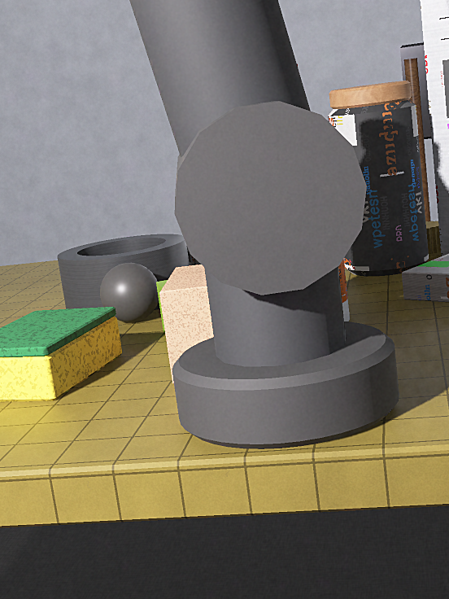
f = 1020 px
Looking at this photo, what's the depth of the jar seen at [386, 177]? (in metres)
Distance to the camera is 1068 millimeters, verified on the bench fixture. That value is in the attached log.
1.068m
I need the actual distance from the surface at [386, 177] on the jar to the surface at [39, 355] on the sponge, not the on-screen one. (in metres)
0.454m
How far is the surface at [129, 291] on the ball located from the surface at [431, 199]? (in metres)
3.689m
